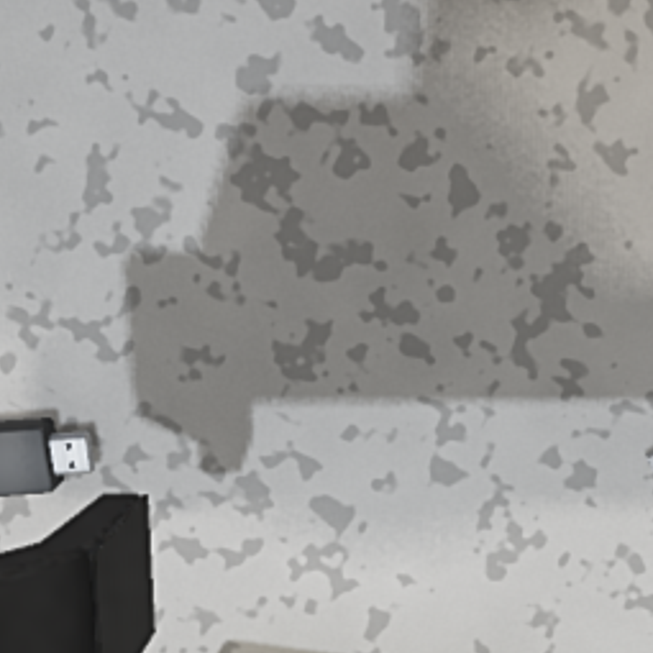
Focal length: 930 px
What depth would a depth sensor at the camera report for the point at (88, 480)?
19cm.
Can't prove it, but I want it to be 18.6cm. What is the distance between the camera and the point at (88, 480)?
Maybe 19cm.
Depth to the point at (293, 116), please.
Its depth is about 16.9cm.
